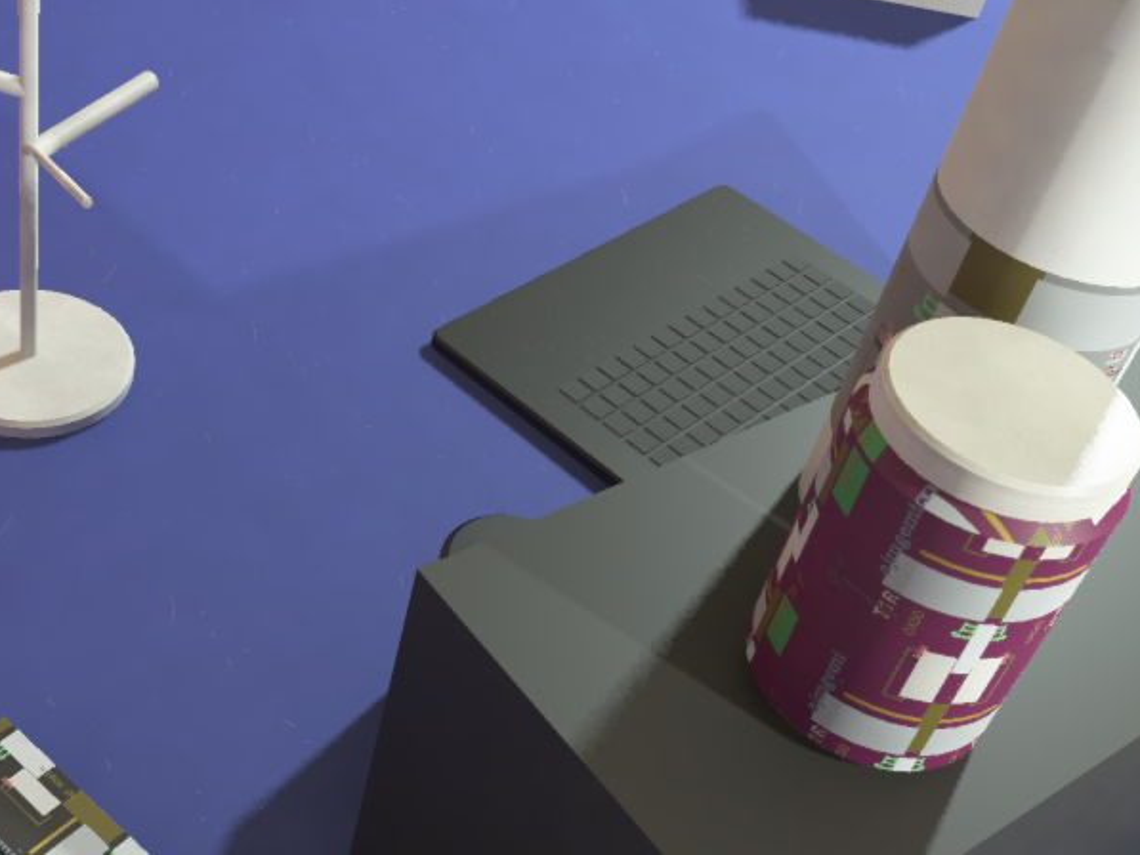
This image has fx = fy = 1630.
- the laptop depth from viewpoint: 110.2 cm.
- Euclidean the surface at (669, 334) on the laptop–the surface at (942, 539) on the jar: 61.5 cm.
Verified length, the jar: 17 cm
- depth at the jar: 53.5 cm.
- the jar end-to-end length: 17 cm.
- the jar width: 9.2 cm.
